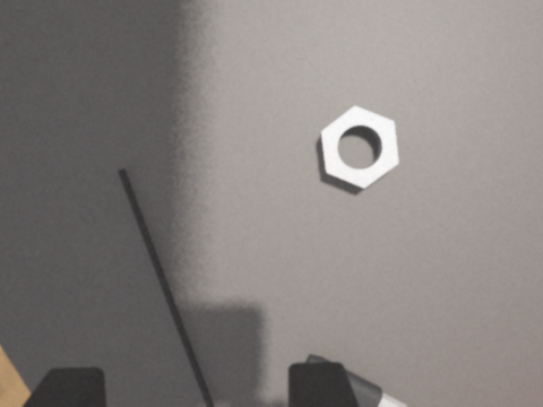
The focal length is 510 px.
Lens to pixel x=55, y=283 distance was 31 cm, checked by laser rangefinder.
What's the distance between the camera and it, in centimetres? 31 cm
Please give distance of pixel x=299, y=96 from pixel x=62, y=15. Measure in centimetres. 14.5 cm
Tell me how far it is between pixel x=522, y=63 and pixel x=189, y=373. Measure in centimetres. 25.5 cm
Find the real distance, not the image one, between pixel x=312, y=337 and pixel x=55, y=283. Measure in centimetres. 15.9 cm
